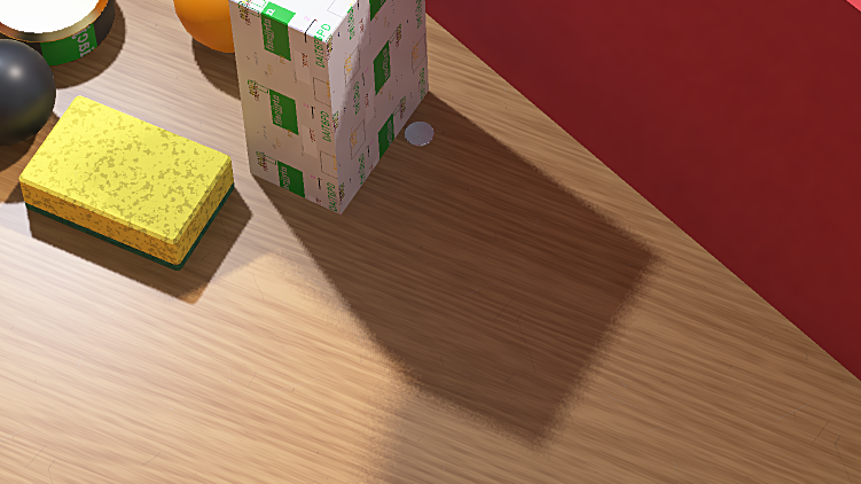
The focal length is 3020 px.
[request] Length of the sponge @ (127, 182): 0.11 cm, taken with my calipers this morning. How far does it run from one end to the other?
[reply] I think there's been a mix-up: it looks like 0.11 metres, not 0.11 cm.
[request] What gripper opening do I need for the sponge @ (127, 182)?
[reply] I'd estimate 0.08 metres.
